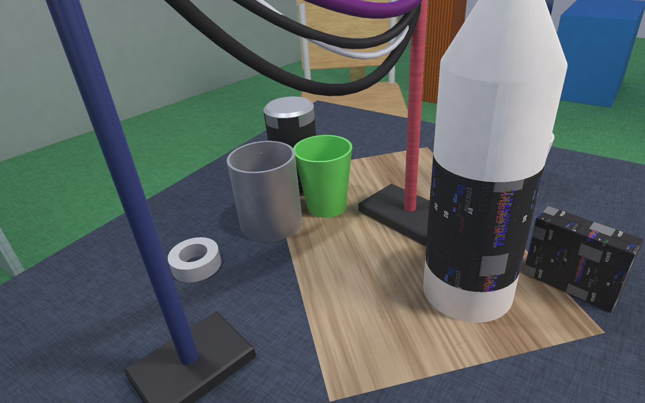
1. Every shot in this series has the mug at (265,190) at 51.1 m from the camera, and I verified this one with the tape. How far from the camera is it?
I think there's been a mix-up: it looks like 51.1 centimeters, not 51.1 m.
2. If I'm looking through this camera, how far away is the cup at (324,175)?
About 54.1 centimeters
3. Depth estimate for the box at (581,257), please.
About 42.4 centimeters
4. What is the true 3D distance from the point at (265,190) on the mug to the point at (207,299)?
About 13.3 centimeters
